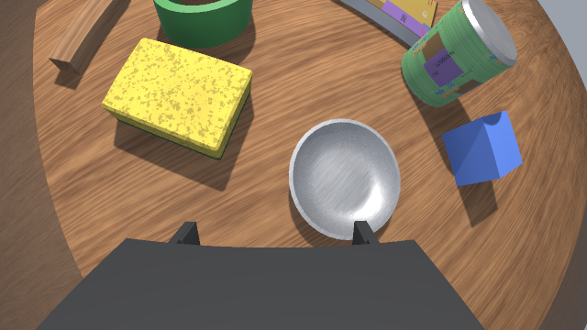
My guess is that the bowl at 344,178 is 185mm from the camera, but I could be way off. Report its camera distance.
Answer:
202mm.
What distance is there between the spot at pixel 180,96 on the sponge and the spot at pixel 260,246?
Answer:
124mm.
